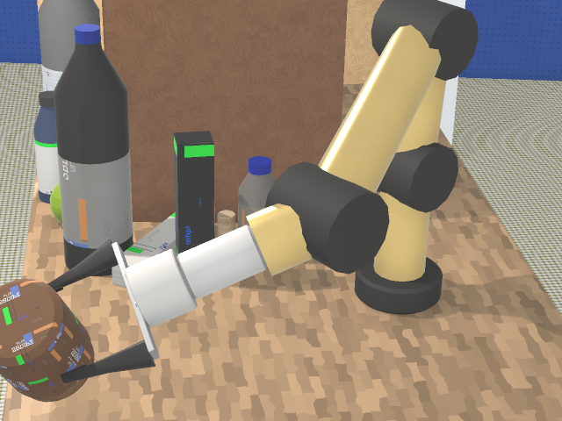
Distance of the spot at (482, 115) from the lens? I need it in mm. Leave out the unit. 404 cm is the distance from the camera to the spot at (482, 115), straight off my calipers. 4040
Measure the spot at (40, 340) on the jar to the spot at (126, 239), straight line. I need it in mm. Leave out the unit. 392
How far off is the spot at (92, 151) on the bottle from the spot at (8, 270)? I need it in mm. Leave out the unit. 1828
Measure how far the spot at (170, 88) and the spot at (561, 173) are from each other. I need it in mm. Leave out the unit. 2461
